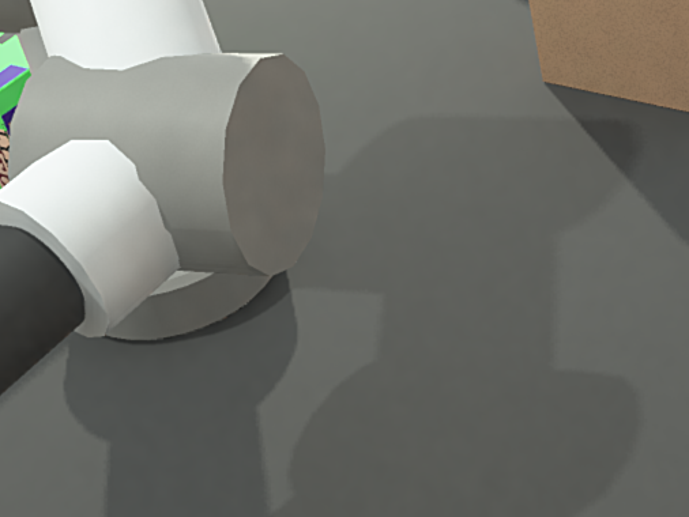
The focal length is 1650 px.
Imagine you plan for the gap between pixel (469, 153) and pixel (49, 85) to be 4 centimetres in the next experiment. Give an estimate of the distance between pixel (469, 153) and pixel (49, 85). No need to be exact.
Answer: 33 centimetres
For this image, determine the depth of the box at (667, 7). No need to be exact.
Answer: 87 centimetres
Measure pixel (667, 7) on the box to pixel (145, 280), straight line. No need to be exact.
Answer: 37 centimetres
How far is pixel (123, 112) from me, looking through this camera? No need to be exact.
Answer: 63 centimetres
